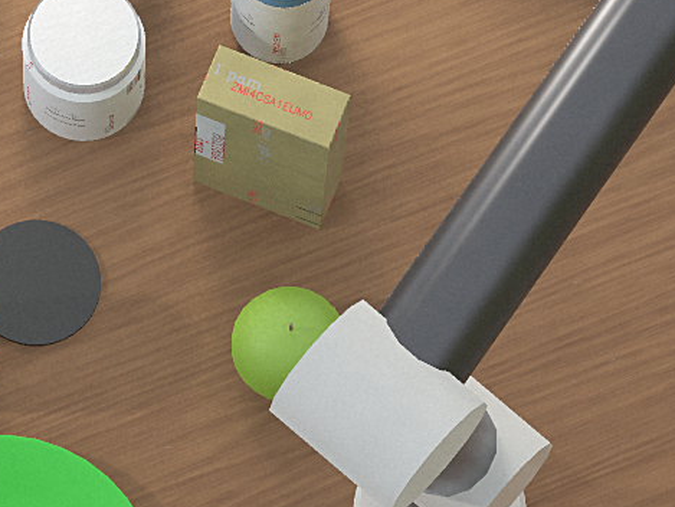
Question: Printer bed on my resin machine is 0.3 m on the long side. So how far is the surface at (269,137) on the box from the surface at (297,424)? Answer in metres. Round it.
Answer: 0.5 m

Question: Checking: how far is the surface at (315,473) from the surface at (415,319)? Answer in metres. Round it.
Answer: 0.5 m

